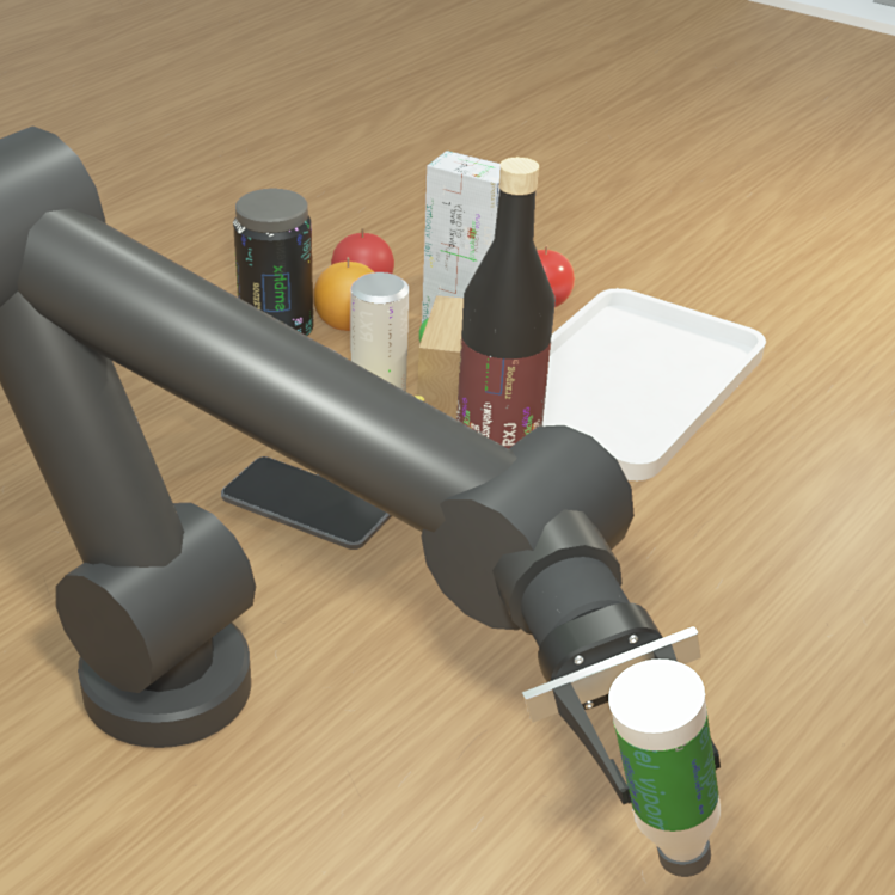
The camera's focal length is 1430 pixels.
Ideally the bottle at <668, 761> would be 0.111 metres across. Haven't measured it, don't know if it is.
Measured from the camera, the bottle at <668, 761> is 0.734 metres away.
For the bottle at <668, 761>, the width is 0.046 metres.
